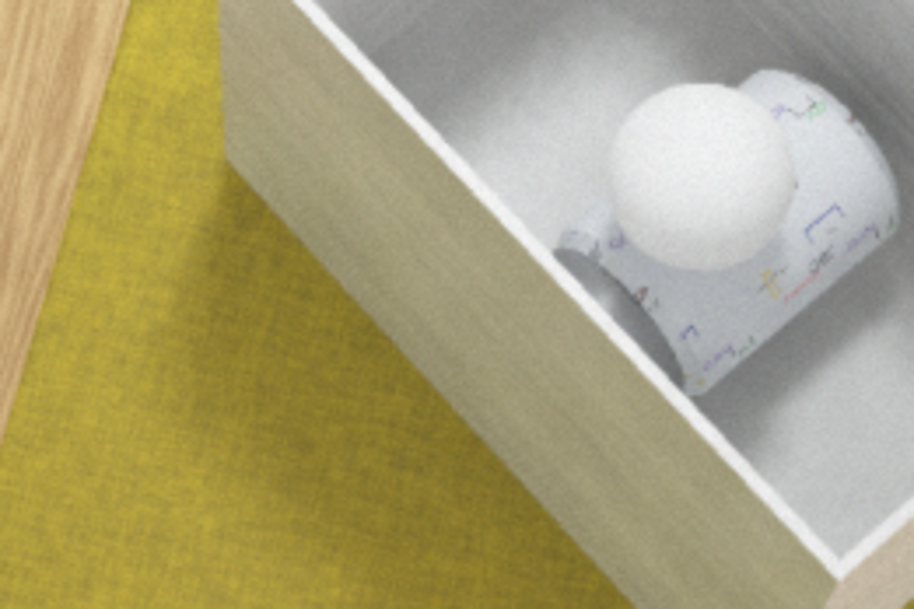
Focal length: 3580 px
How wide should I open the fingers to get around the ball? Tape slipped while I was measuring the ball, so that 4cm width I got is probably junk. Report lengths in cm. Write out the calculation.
Distance from the camera: about 125.5 cm
Opposite edges: (607, 176), (793, 176)
Size in the image = 793 - 607 = 186 px
Physical size = distance from the camera * size in the image / focal length = 125.5 * 186 / 3580 = 6.5 cm
